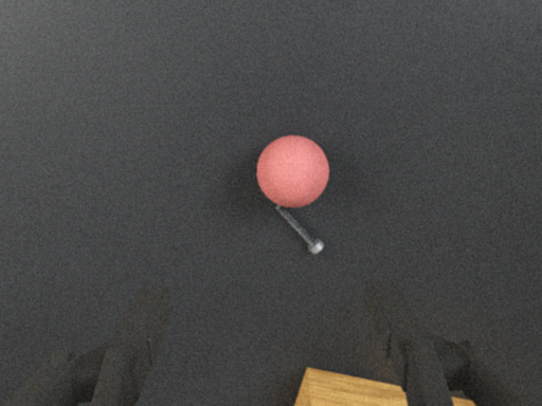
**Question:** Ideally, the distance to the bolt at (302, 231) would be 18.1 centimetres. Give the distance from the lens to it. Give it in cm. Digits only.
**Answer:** 24.7

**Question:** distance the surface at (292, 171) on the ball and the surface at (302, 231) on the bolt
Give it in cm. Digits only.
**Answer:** 4.8

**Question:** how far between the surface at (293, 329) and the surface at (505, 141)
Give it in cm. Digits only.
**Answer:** 14.7

